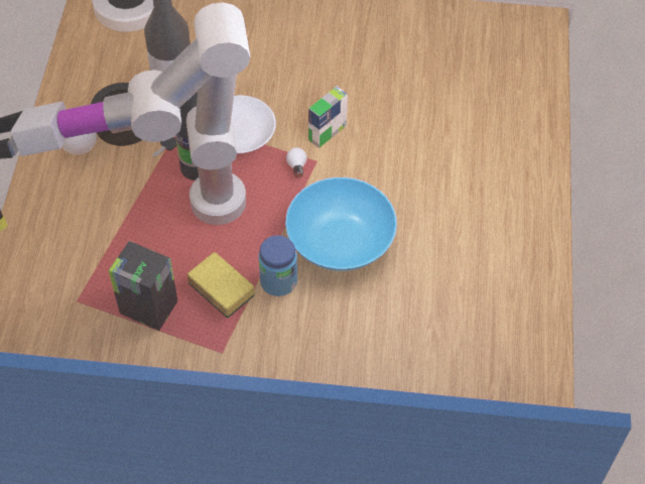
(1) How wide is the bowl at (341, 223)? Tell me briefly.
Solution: 0.6 ft, roughly.
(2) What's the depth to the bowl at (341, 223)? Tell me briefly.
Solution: Close to 6.7 ft.
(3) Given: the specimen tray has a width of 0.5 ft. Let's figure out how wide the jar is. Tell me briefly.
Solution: About 0.2 ft across.
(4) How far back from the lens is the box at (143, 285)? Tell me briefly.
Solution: 6 ft or so.
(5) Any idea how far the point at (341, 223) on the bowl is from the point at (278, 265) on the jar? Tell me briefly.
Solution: Around 0.7 ft.
